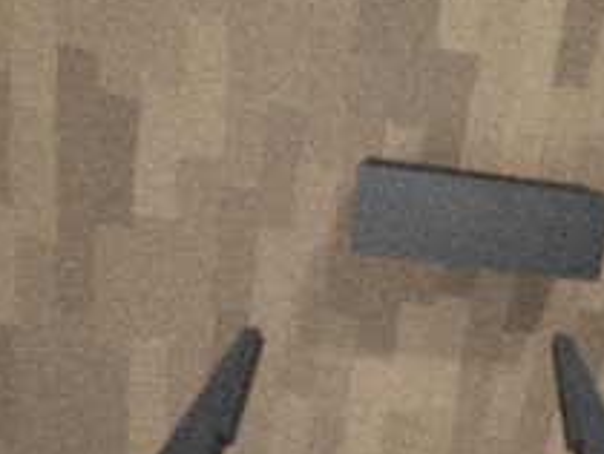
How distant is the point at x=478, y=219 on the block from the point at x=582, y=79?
7.4 centimeters

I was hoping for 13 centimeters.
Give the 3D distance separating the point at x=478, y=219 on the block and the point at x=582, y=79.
7.4 centimeters

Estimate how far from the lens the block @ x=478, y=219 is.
16.5 centimeters

